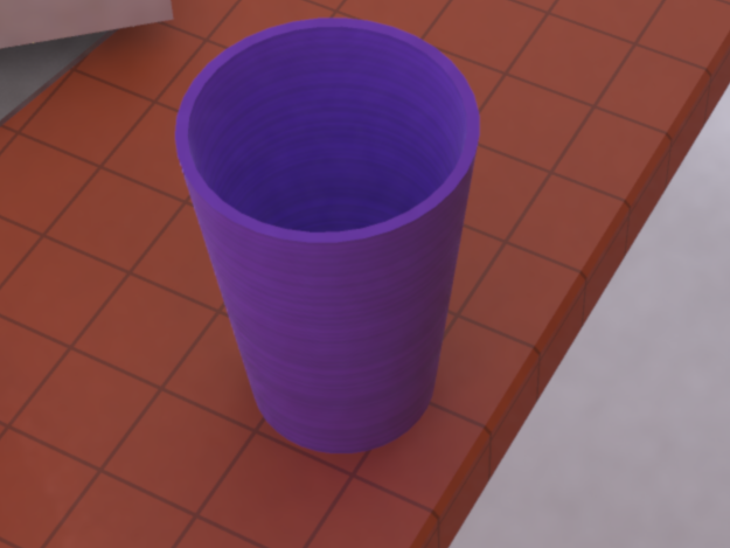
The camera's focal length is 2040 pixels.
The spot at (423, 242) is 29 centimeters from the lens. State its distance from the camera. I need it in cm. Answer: 29 centimeters
